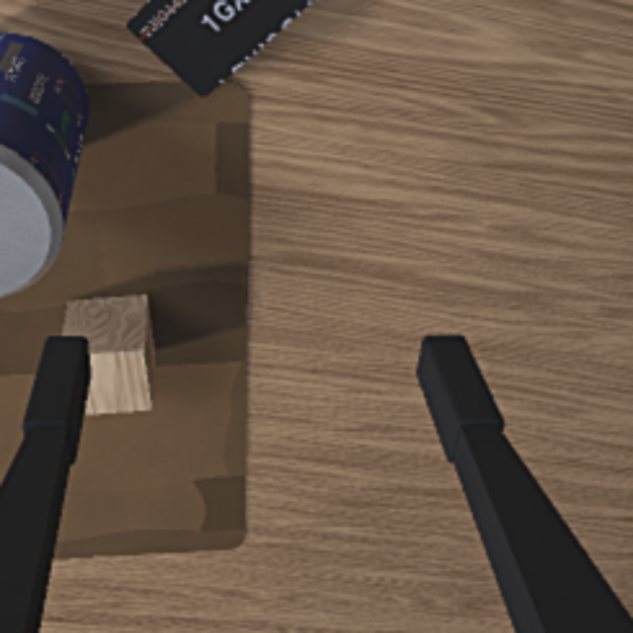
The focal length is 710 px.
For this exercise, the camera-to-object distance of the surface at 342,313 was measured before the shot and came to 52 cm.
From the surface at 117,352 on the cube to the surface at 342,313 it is 16.5 cm.
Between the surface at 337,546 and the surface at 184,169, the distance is 42.3 cm.
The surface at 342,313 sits 52 cm from the camera.
